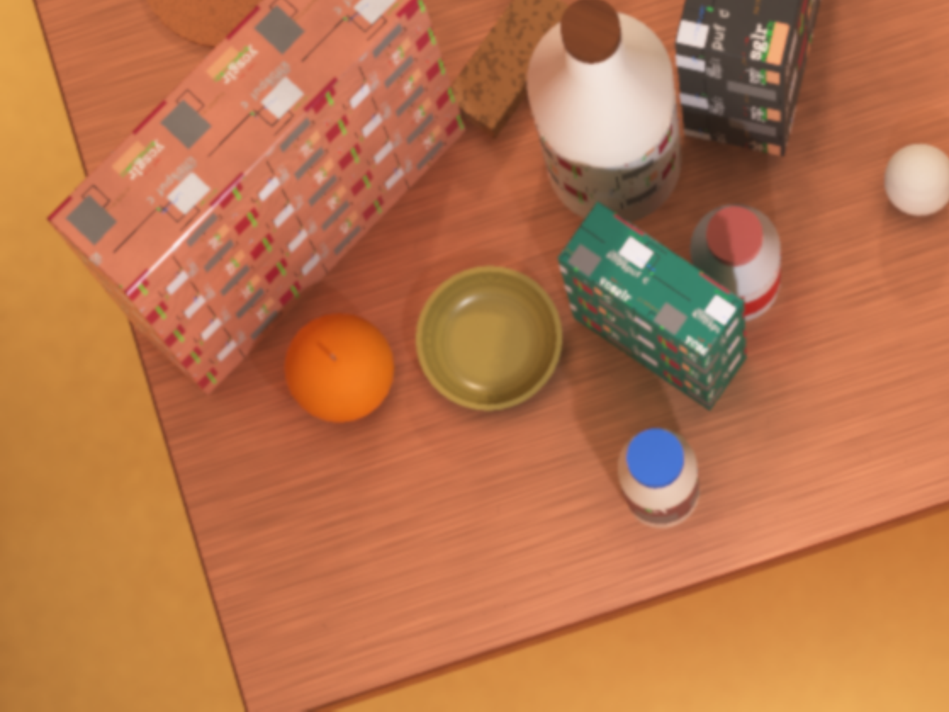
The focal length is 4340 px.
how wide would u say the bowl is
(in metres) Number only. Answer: 0.08
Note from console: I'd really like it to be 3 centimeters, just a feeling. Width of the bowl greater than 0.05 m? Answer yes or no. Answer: yes
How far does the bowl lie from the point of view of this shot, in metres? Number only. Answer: 2.41
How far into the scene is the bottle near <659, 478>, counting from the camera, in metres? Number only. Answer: 2.28
